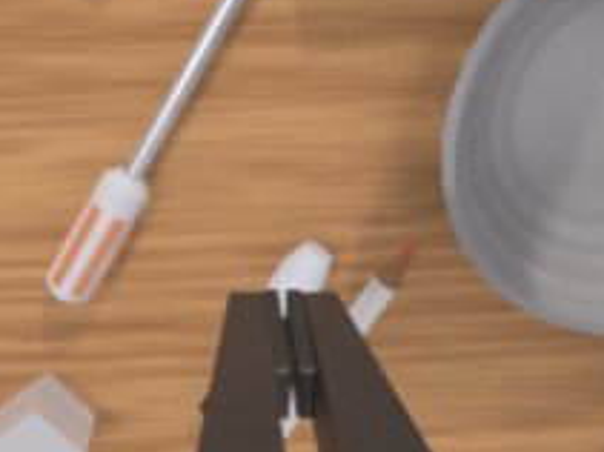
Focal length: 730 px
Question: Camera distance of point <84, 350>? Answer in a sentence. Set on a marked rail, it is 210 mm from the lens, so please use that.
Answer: In camera coordinates, point <84, 350> has a depth of 210 mm.

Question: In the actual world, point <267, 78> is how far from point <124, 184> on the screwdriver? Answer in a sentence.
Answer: A string stretched from point <124, 184> on the screwdriver to point <267, 78> would measure 45 mm.

